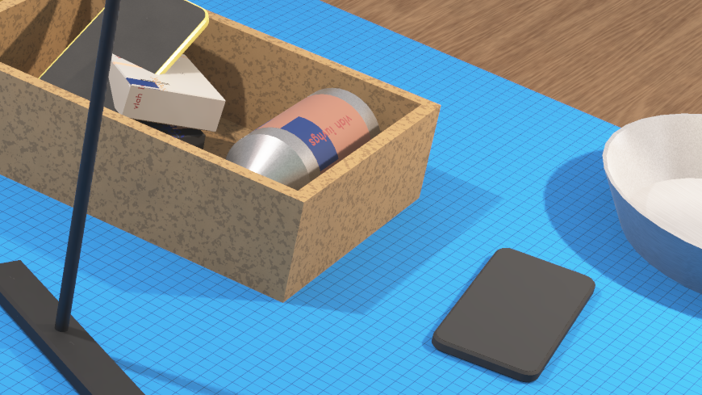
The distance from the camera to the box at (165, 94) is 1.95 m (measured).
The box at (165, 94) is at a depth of 1.95 m.
